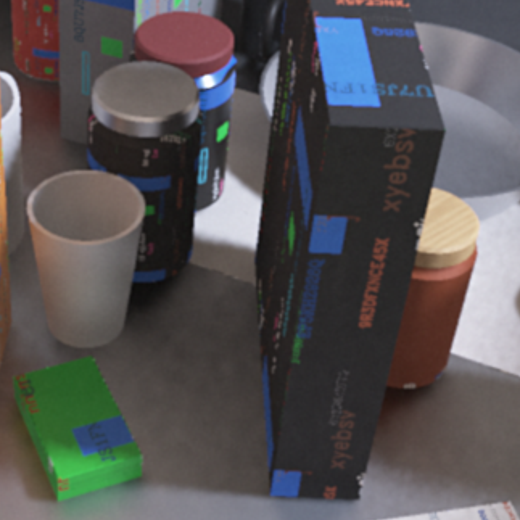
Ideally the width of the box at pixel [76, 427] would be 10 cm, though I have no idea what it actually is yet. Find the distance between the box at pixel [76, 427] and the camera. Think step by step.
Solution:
True size ≈ 5.3 cm
Edge pixels: (35, 444), (119, 409)
Size in pixels = sqrt((119 - 35)^2 + (444 - 409)^2) = 91 px
Focal length ≈ 1190 px
Depth = focal length * true size / size in pixels = 1190 * 5.3 / 91 = 69.3 cm
